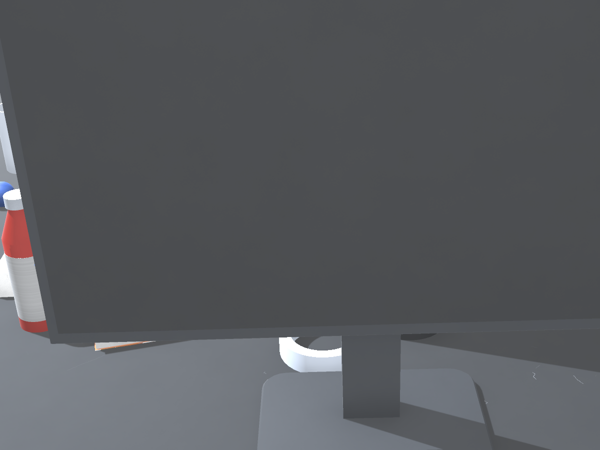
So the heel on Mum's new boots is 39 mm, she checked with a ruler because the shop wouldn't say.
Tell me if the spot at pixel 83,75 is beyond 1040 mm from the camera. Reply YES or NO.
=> NO
